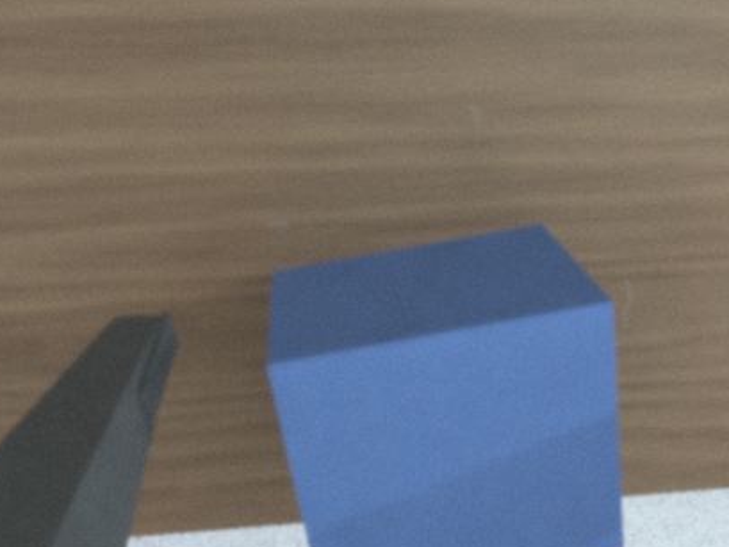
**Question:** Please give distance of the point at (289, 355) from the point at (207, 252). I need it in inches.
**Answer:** approx. 1.2 inches

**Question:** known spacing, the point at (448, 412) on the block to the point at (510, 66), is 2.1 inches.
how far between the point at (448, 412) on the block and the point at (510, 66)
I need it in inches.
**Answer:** 2.1 inches

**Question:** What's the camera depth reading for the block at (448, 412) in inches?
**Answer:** approx. 4 inches

